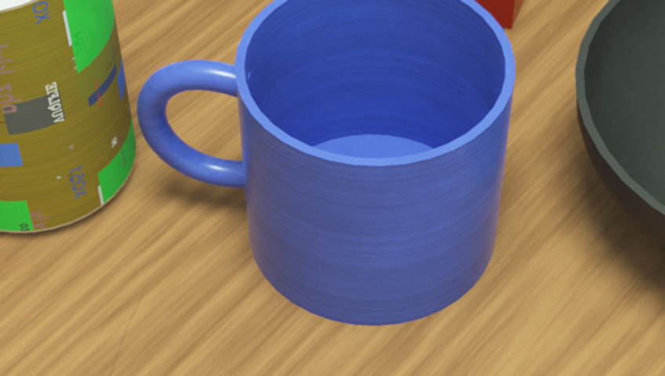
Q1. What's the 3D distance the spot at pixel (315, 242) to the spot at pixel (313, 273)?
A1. It comes to 0.7 inches.

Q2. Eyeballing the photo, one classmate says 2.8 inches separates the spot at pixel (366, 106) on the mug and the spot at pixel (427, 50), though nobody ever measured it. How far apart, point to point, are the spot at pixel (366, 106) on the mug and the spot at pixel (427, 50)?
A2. I get 1.5 inches.

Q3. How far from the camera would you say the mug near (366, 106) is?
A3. That's 20.5 inches.

